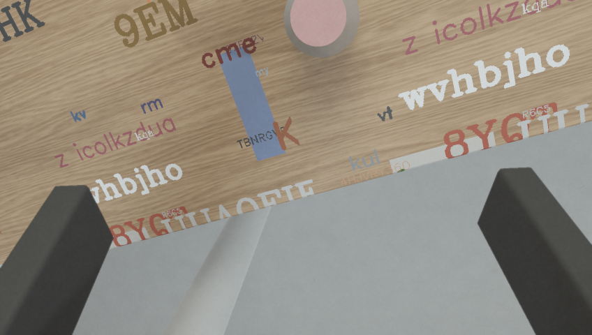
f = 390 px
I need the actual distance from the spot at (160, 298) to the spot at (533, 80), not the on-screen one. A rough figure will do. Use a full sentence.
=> The segment joining the spot at (160, 298) and the spot at (533, 80) has a length of 56 inches.
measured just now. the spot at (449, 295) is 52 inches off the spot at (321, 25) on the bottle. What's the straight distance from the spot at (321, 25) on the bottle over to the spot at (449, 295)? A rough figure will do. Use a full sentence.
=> The distance from the spot at (321, 25) on the bottle to the spot at (449, 295) is 52 inches.
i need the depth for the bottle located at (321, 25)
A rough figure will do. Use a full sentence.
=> In camera coordinates, the bottle located at (321, 25) has a depth of 8 inches.
